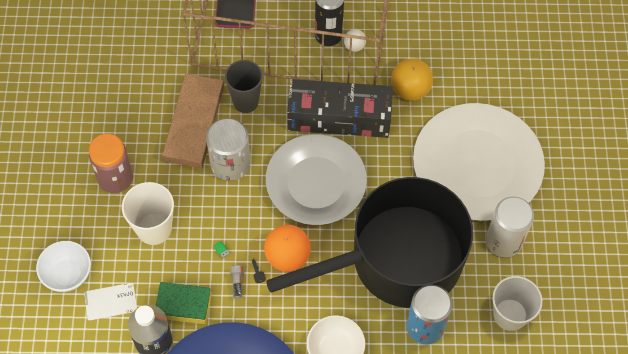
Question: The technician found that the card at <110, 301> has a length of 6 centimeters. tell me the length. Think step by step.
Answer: Physical size ~ 6.0 cm (from the question)
There's nothing to calculate: the length is 6.0 cm.
